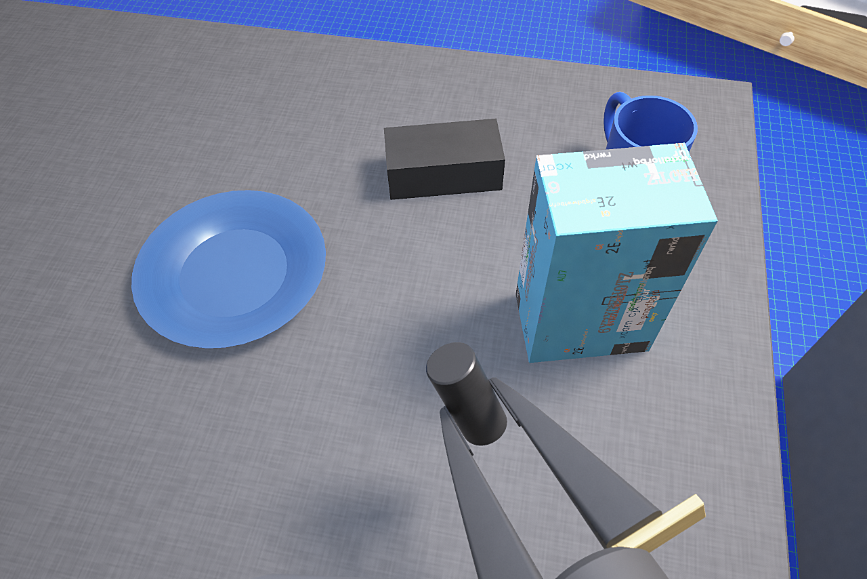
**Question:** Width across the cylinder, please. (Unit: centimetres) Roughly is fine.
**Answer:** around 3 centimeters

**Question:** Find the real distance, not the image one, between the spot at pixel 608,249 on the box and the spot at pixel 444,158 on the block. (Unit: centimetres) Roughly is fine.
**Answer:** around 23 centimeters

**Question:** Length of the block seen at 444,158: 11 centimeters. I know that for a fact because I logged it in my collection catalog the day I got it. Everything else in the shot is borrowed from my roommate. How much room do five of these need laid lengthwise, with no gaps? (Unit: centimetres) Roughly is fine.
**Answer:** 55 centimeters

